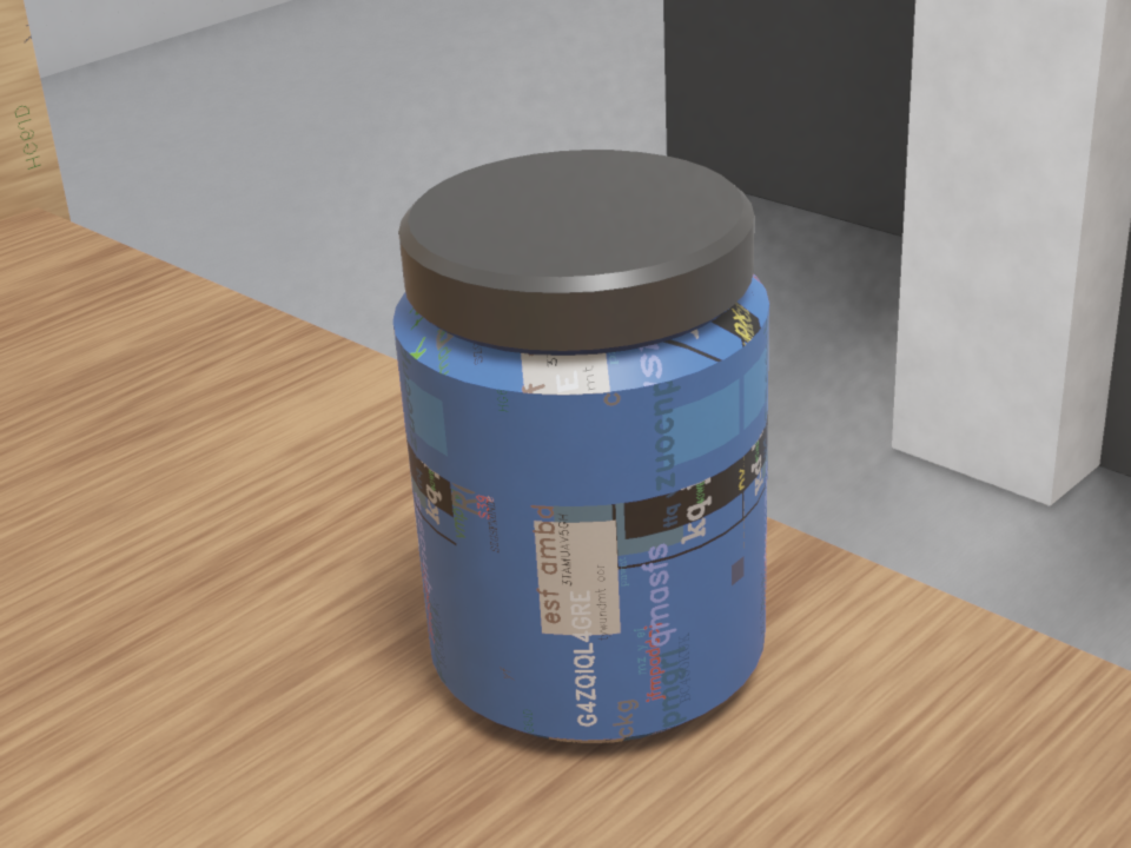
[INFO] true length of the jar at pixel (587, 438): 12 cm.
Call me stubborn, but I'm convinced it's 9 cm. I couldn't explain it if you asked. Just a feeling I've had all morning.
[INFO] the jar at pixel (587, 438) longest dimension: 12 cm.
